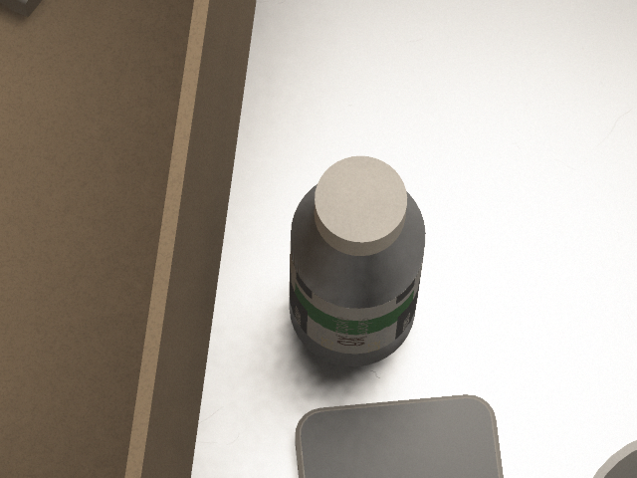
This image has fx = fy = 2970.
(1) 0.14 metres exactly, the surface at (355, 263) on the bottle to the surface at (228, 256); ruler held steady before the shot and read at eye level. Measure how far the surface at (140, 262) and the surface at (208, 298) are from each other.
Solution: ~0.068 metres
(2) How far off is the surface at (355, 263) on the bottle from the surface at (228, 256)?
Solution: 0.14 metres
